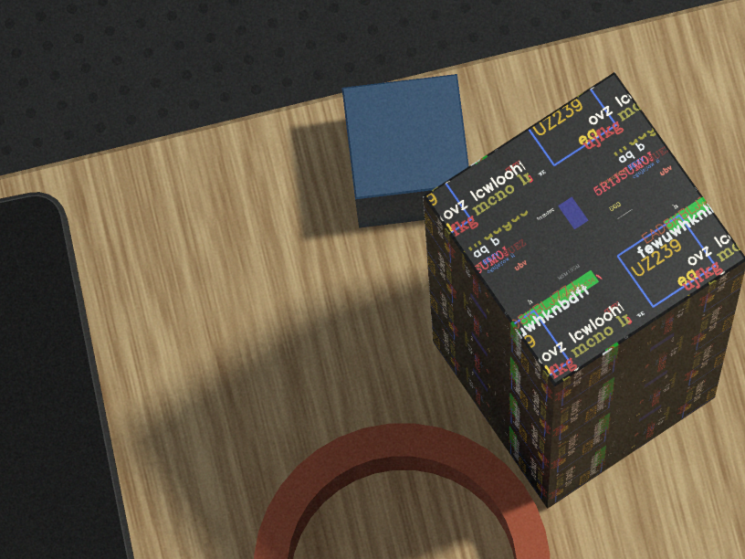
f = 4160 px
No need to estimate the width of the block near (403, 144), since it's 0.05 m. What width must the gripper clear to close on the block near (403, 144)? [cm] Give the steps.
Actual size = 5.0 cm (from the question)
So the width is 5.0 cm.
